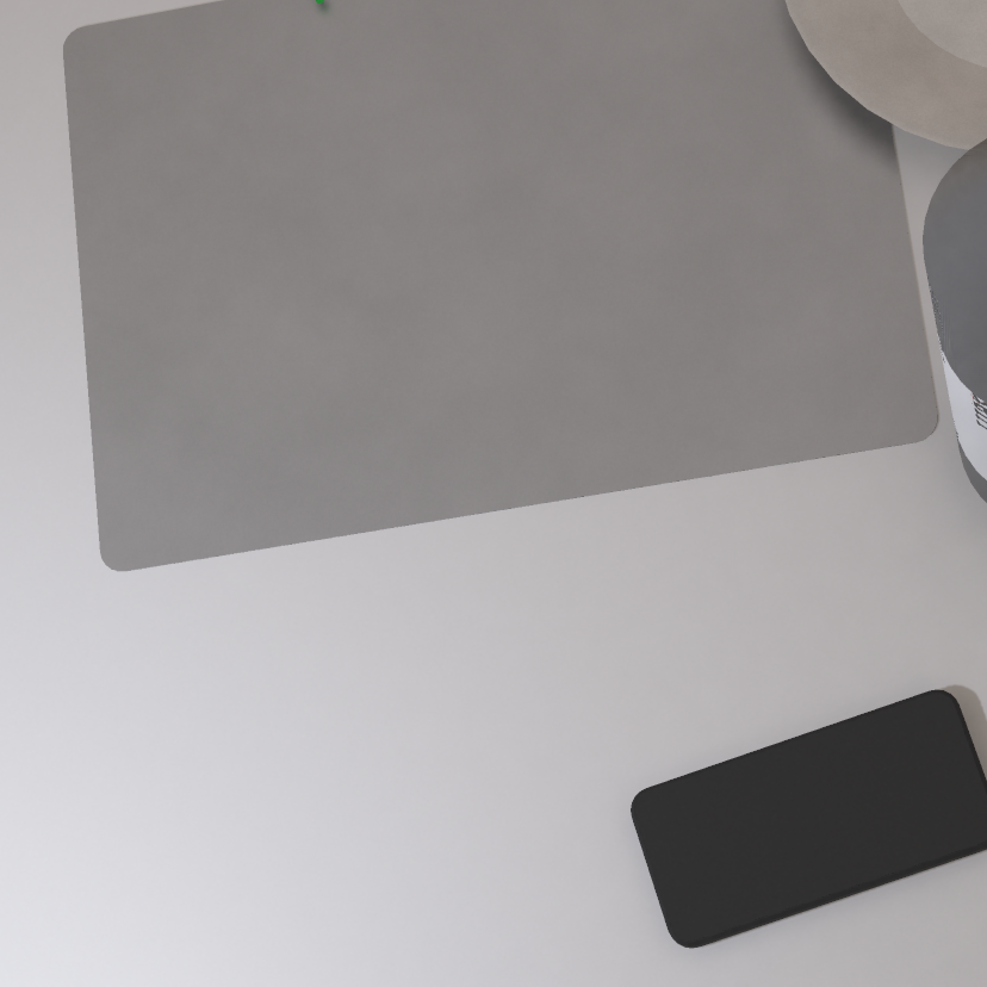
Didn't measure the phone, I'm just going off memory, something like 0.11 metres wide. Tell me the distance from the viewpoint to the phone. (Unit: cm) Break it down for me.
Real size ≈ 6.9 cm
Edge pixels: (788, 739), (842, 897)
Apparent size = √((842 − 788)² + (897 − 739)²) = 167 px
Focal length ≈ 3230 px
Depth = focal length × real size ÷ apparent size = 3230 × 6.9 ÷ 167 = 133.5 cm
